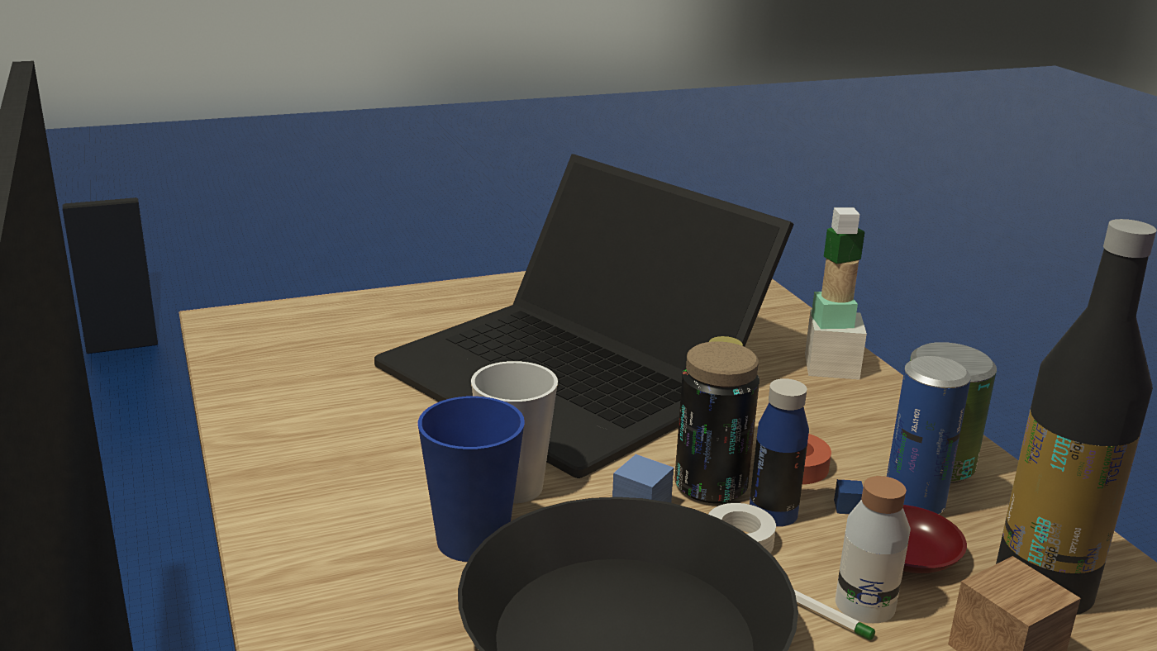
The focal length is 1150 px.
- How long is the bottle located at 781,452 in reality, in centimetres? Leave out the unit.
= 12
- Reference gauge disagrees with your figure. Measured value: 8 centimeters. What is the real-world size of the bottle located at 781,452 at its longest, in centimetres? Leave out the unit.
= 8
